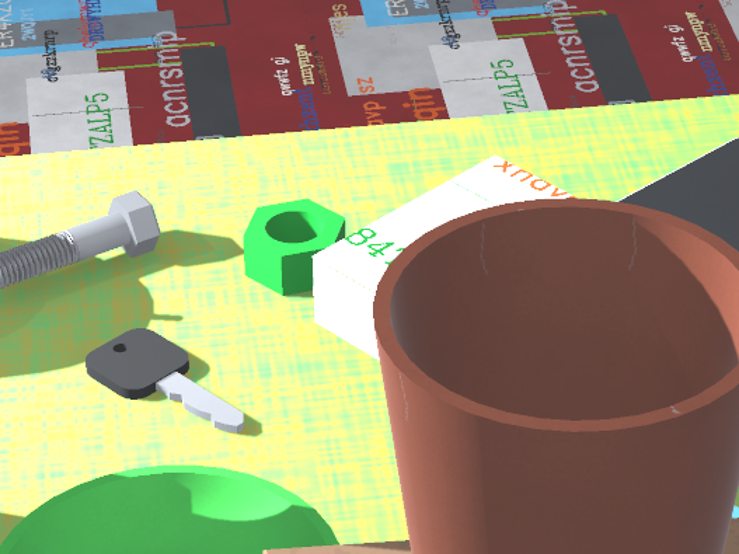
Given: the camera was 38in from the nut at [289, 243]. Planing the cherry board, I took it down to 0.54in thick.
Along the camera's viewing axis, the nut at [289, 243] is 38in out.
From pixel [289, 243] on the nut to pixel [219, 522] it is 6in.
